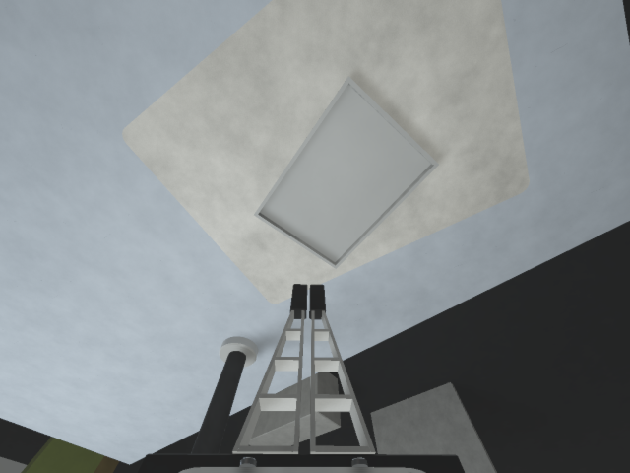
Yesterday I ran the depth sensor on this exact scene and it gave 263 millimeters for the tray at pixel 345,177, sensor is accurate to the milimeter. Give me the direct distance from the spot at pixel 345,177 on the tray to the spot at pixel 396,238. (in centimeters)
11 cm

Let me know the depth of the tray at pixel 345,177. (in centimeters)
26.3 cm

